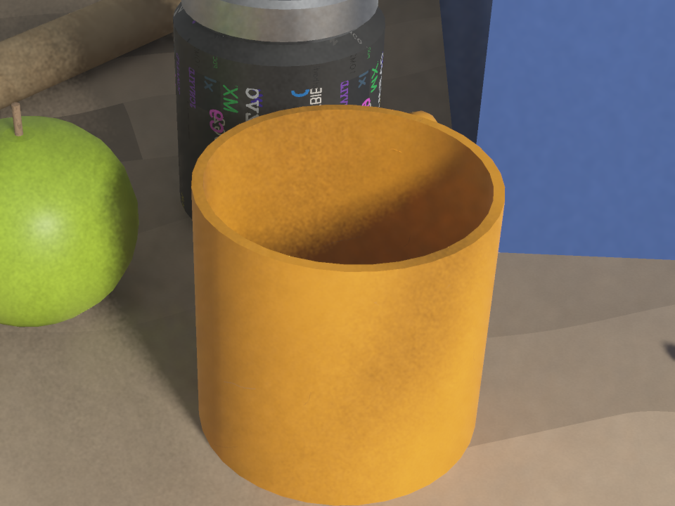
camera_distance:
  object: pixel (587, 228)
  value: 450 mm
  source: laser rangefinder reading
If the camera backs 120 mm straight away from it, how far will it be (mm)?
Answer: 570 mm
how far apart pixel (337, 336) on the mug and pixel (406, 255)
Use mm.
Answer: 82 mm
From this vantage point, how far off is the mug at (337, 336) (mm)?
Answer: 321 mm
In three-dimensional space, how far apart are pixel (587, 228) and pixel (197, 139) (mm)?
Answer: 138 mm
